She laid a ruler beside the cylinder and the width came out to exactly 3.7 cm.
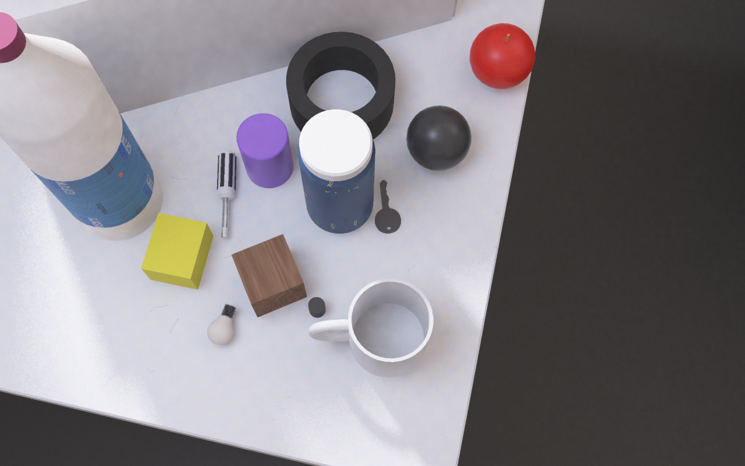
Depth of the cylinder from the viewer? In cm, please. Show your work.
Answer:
True size ≈ 3.7 cm (as stated)
Opposite edges: (242, 157), (289, 144)
Apparent size = √((289 − 242)² + (157 − 144)²) = 49 px
Focal length ≈ 850 px
Distance from the camera = focal length × true size / apparent size = 850 × 3.7 / 49 = 64.2 cm
